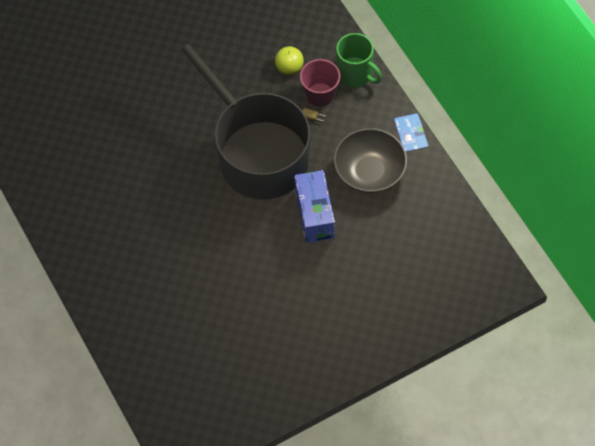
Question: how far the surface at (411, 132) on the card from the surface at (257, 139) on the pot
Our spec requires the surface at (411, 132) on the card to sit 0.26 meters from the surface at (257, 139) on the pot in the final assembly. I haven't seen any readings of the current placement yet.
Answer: 0.34 meters

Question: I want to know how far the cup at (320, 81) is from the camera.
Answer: 3.72 meters

